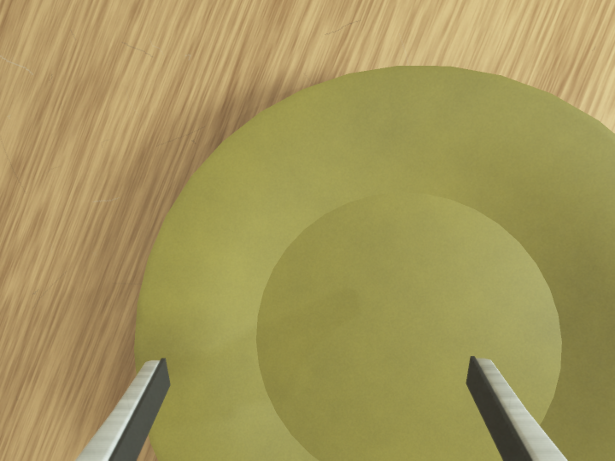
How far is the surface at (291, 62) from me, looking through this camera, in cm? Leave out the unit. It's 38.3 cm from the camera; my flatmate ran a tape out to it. 38.3
